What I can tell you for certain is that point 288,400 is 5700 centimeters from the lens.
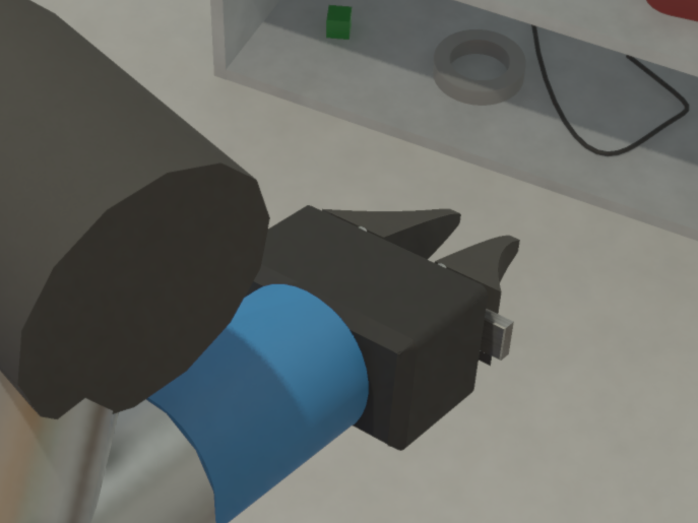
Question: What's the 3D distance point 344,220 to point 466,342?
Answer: 7.1 centimeters.

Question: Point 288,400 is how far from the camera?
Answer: About 48.6 centimeters, going by the photo. Is 5700 centimeters a typo?

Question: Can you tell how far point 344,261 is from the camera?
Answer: 53.9 centimeters.

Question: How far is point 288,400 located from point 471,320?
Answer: 7.8 centimeters.

